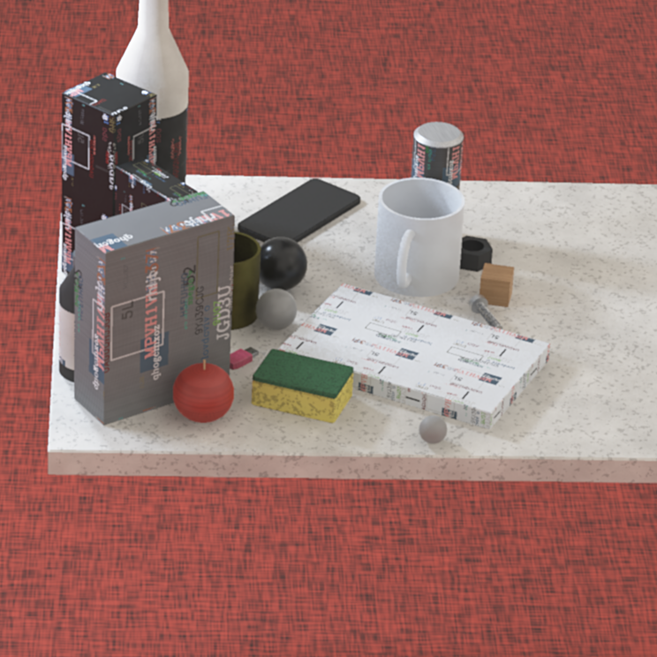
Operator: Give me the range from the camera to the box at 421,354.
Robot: ~3.33 meters
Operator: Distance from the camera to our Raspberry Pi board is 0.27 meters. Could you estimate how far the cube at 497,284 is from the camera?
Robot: ~3.44 meters
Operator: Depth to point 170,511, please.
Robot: ~4.19 meters
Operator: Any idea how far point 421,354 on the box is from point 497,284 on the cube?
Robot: ~0.16 meters
